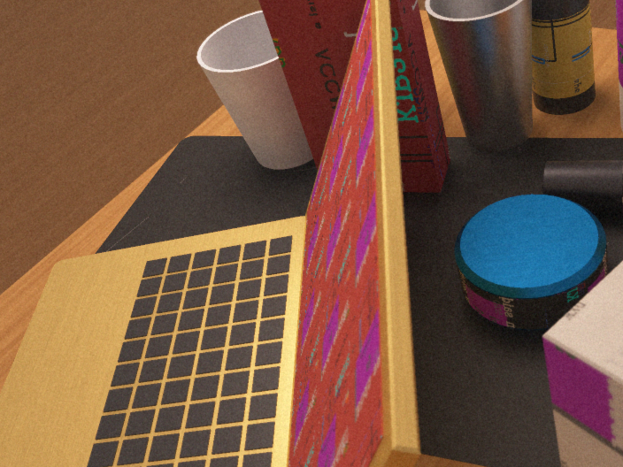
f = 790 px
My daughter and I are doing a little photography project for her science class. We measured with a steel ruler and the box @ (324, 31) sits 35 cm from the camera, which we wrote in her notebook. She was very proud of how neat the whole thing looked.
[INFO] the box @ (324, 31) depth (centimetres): 35
